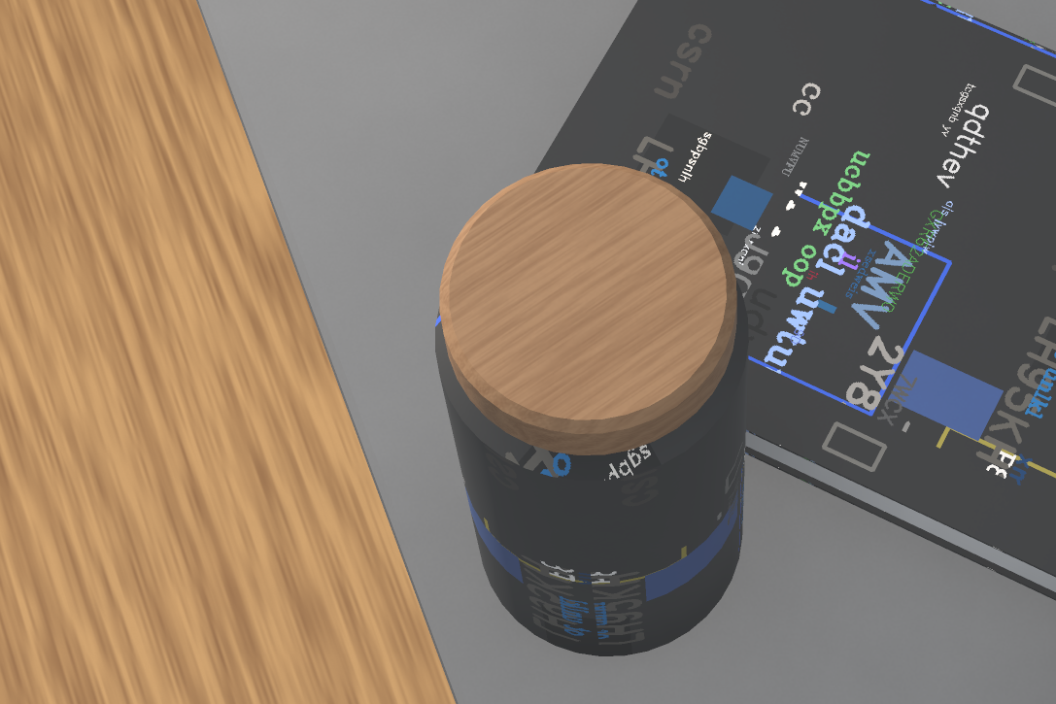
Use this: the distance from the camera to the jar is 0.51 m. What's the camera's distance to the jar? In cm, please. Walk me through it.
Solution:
Depth = 51.0 cm (given)
No estimate is needed, so the answer is 51.0 cm.
